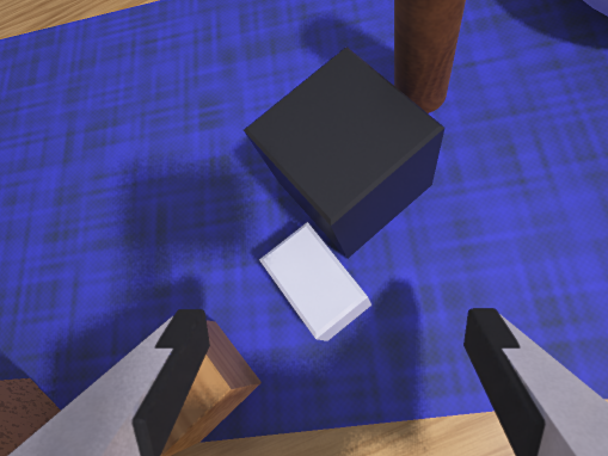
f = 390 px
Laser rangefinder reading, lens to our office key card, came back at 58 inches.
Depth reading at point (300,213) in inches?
6.8
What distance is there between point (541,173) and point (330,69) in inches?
3.8
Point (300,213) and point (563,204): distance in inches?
4.2
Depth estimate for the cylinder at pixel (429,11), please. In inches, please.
4.7
